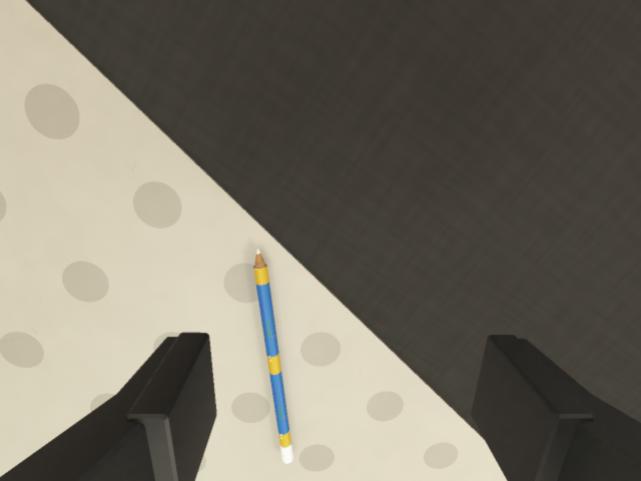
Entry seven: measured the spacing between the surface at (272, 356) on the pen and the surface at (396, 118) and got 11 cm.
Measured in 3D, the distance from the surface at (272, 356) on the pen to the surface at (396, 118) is 11 cm.
